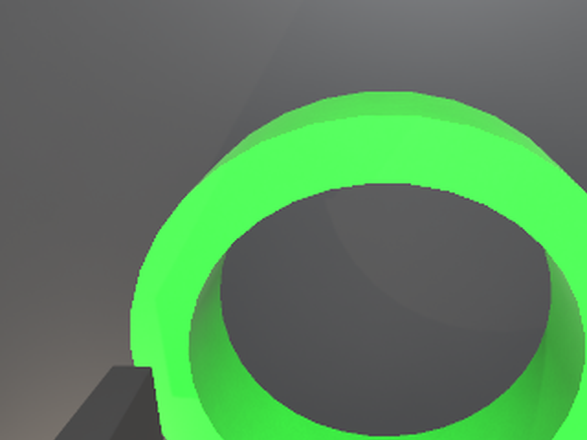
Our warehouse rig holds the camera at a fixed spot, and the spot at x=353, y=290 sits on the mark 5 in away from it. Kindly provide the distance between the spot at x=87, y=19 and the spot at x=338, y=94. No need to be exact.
2 in
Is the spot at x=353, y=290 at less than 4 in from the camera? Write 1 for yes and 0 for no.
0
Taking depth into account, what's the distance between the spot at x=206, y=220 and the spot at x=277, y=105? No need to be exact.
1 in
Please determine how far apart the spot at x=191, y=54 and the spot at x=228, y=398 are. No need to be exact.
3 in
